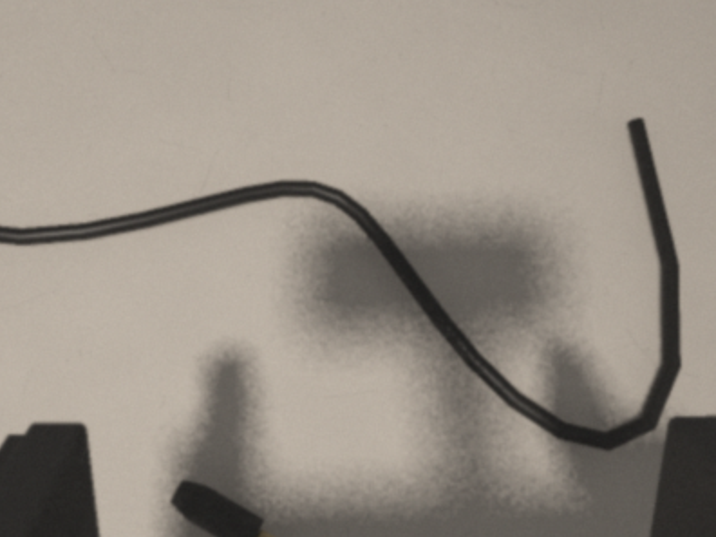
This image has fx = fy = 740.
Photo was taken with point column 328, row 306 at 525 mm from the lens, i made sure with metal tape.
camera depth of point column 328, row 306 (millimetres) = 525
